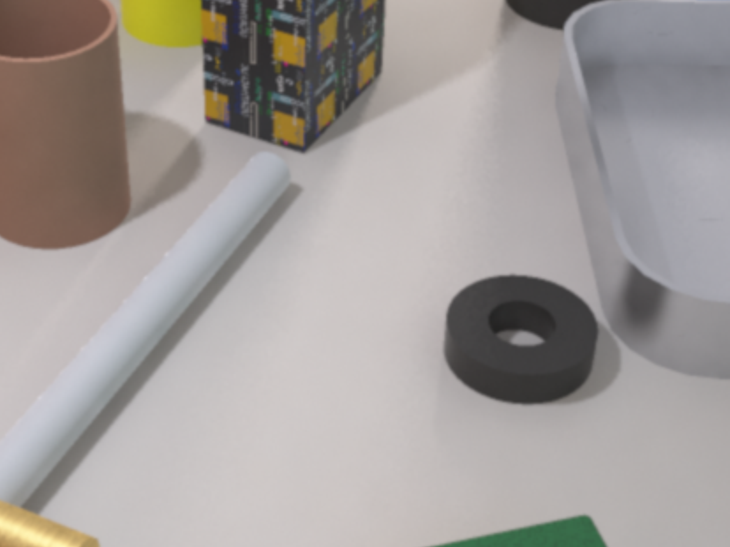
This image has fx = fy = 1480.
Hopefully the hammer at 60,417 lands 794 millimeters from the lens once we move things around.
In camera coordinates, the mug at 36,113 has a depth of 713 millimeters.
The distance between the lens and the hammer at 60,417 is 639 millimeters.
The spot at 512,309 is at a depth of 721 millimeters.
